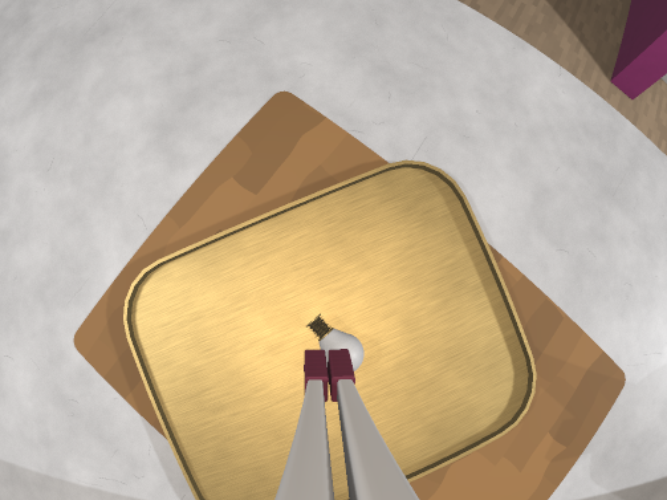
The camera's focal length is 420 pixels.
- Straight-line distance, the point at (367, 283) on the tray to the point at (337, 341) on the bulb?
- 5.3 cm.
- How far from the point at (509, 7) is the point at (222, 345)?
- 164 cm.
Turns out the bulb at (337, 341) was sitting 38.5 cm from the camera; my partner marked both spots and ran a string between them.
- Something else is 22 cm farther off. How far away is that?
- 60.5 cm.
